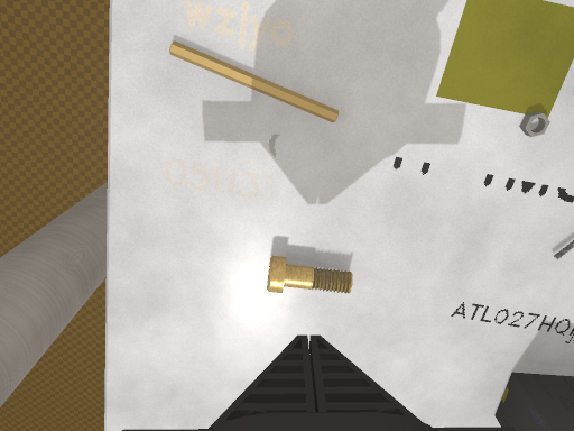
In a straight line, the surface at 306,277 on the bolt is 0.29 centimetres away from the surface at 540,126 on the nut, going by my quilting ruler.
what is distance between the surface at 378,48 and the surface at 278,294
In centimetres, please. 13.4 centimetres
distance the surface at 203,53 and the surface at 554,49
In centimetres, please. 15.2 centimetres or so.
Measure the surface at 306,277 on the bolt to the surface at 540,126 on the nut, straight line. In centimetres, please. 0.29 centimetres can't be right. It looks like about 13 centimetres.
